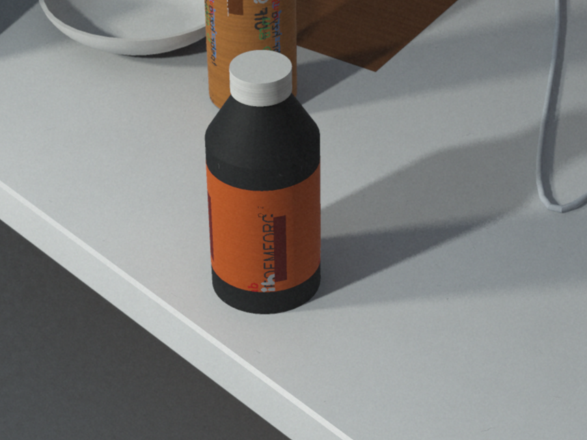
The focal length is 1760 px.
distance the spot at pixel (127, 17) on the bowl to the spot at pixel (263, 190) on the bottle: 31 cm
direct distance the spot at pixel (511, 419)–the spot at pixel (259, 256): 15 cm
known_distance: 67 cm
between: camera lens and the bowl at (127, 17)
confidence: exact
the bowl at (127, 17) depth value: 67 cm
